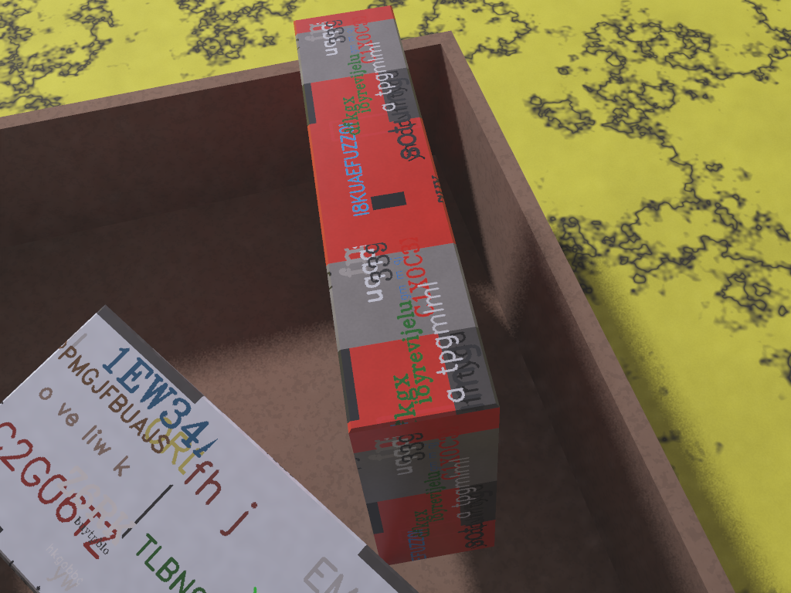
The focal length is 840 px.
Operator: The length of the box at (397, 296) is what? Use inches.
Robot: 7.7
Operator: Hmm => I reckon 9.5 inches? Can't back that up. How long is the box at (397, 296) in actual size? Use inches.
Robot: 7.7
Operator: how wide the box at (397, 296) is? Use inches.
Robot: 1.5
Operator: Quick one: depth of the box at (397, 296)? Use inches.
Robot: 8.9
